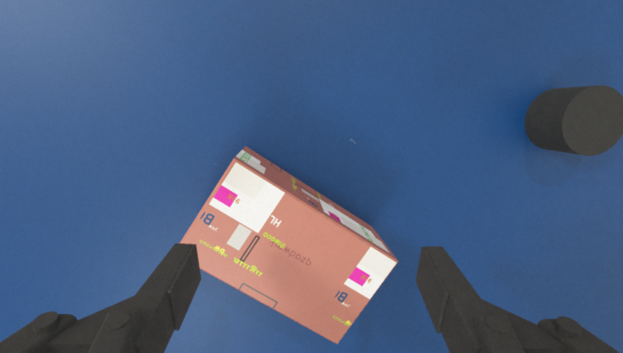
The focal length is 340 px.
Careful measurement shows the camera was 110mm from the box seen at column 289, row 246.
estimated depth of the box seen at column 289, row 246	110mm
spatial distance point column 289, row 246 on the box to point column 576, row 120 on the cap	114mm
